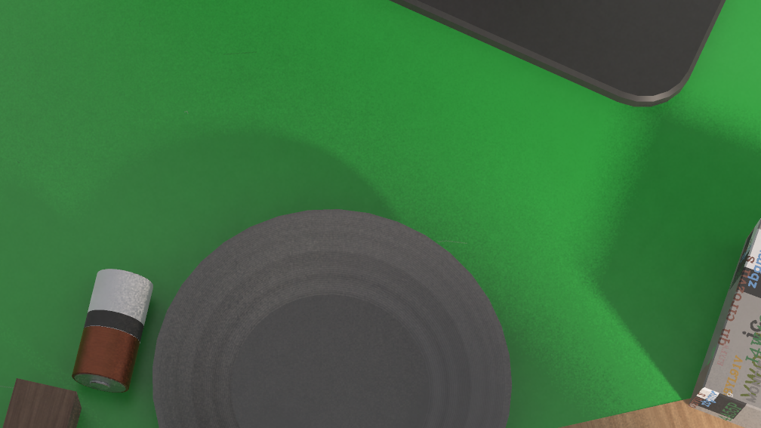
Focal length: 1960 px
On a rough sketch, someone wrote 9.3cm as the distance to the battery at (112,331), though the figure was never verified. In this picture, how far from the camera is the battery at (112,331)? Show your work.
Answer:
Actual span ~ 5.4 cm
Edges: (98, 389), (128, 271)
Apparent span = sqrt((128 - 98)**2 + (389 - 271)**2) = 122 px
Depth = focal length * actual span / apparent span = 1960 * 5.4 / 122 = 86.8 cm
